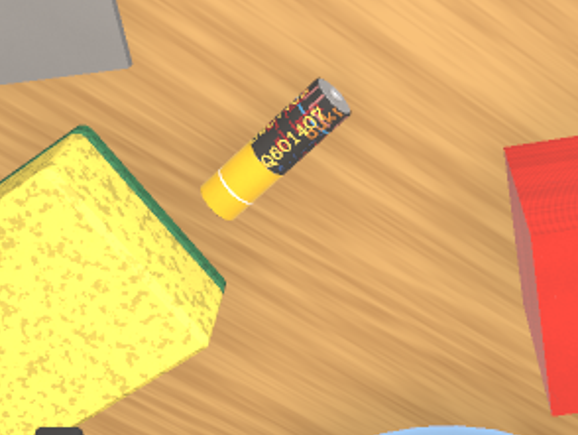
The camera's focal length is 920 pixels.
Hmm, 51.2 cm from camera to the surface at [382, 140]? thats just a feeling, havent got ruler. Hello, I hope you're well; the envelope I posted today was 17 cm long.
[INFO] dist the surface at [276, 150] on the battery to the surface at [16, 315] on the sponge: 8.8 cm.
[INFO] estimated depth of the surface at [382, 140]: 27.8 cm.
